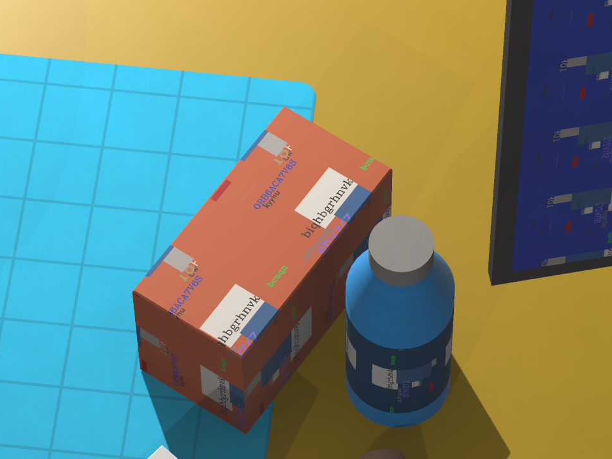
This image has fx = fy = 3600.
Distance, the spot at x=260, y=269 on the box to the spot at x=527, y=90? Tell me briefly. Somewhere around 0.7 feet.
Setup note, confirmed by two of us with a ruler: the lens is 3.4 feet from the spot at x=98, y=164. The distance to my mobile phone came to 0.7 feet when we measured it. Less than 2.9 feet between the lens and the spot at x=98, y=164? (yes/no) no
